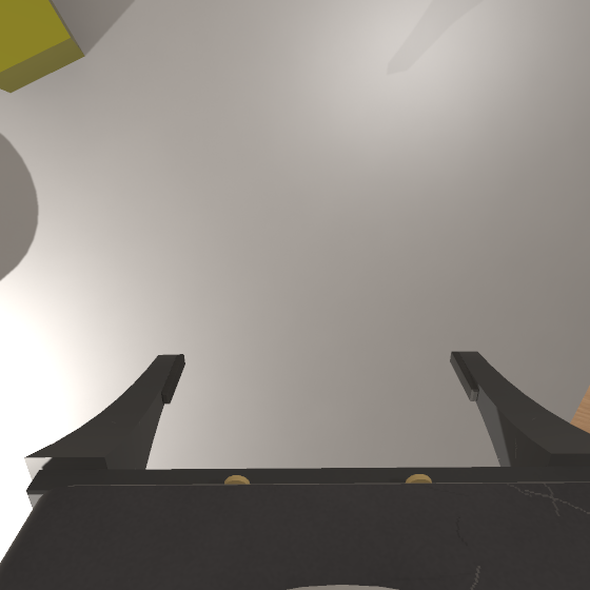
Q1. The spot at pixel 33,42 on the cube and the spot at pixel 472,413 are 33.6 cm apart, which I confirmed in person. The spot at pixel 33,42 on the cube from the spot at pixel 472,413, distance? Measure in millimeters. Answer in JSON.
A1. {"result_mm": 336}

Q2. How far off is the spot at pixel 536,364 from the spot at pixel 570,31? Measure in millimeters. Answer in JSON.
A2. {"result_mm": 219}

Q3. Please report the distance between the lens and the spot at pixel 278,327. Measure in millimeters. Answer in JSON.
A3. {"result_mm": 283}

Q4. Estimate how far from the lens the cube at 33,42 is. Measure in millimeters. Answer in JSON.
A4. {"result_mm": 182}

